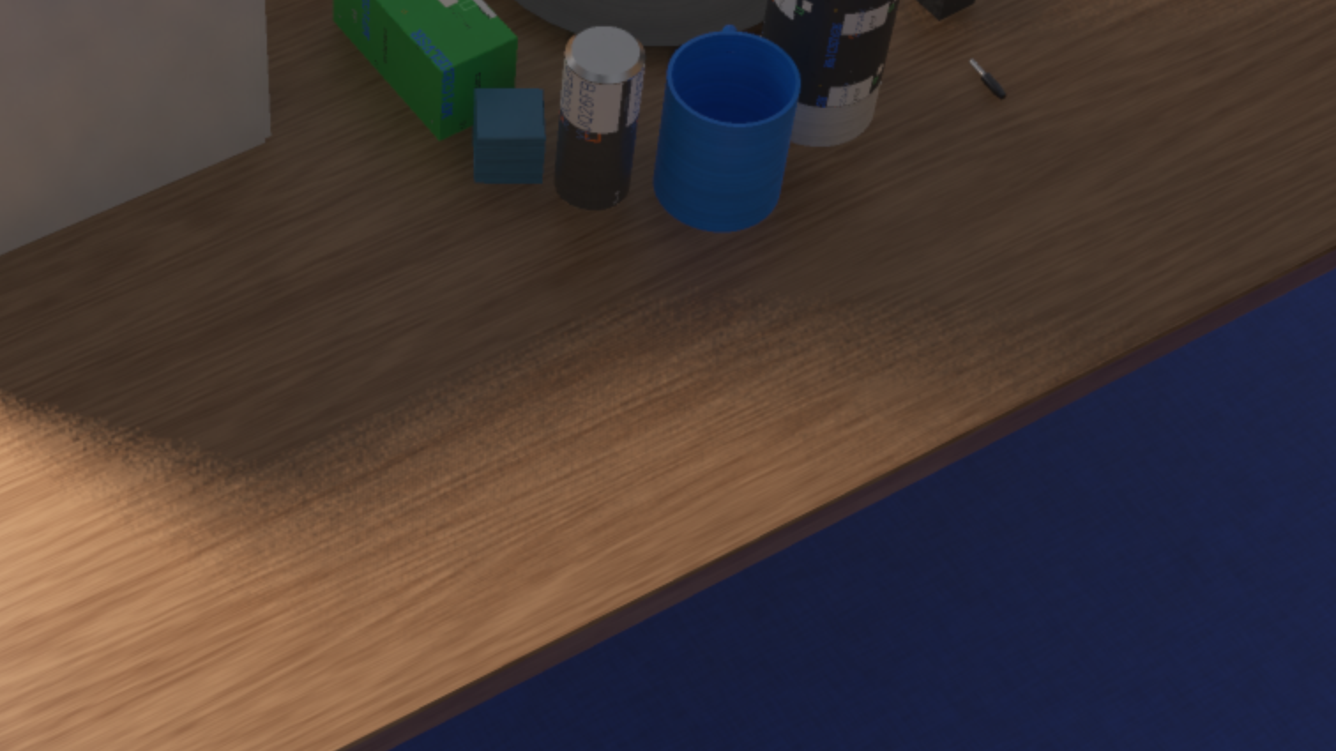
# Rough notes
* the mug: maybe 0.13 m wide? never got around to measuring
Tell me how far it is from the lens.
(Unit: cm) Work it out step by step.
True span ≈ 8.5 cm
Edge pixels: (662, 117), (788, 141)
Apparent span = √((788 - 662)² + (141 - 117)²) = 128 px
Focal length ≈ 2510 px
Depth = focal length × true span / apparent span = 2510 × 8.5 / 128 = 166.7 cm
